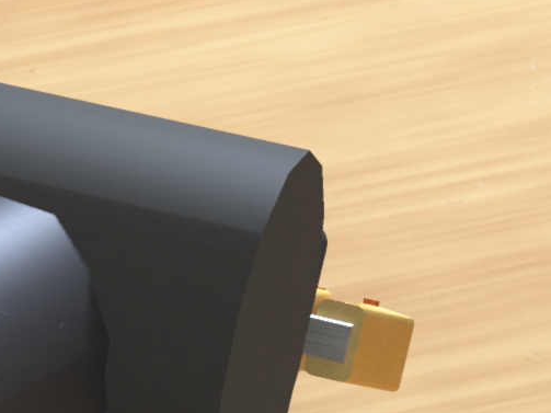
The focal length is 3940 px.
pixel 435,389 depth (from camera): 137.5 cm
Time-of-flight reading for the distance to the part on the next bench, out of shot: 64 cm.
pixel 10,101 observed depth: 84.3 cm
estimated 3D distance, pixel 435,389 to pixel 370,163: 11.9 cm
